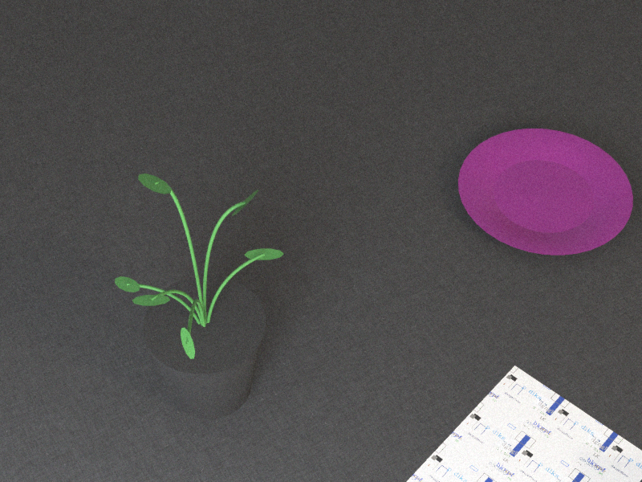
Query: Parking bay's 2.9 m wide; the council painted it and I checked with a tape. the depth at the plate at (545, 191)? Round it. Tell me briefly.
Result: Roughly 1.7 m.
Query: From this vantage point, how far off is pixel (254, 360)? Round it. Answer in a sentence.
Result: I'd estimate 1.4 m.
